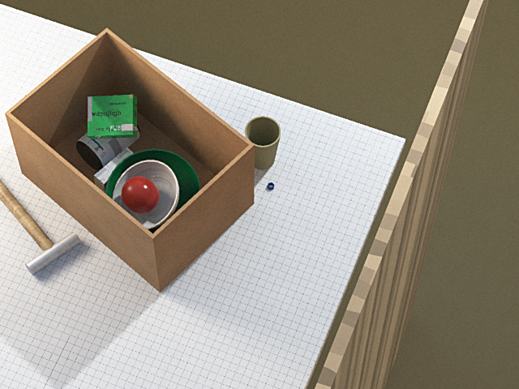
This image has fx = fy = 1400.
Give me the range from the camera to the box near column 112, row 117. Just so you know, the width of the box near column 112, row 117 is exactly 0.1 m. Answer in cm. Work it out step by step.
Real size ≈ 10.0 cm (your figure)
Edge pixels: (87, 117), (136, 117)
Apparent size = 136 − 87 = 49 px
Depth = focal length × real size / apparent size = 1400 × 10.0 / 49 = 285.7 cm
